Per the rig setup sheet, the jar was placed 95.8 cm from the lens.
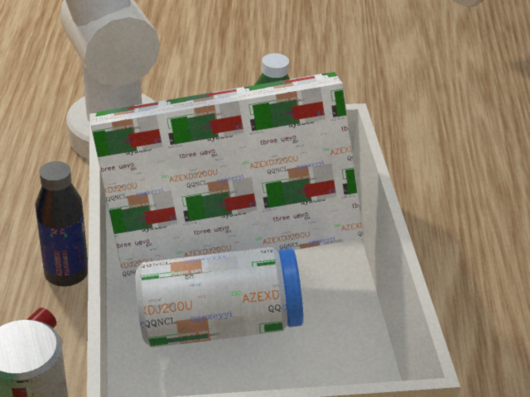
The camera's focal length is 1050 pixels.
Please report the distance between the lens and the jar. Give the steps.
Distance from the camera: about 95.8 cm, as given
There's nothing to calculate: the depth is 95.8 cm.
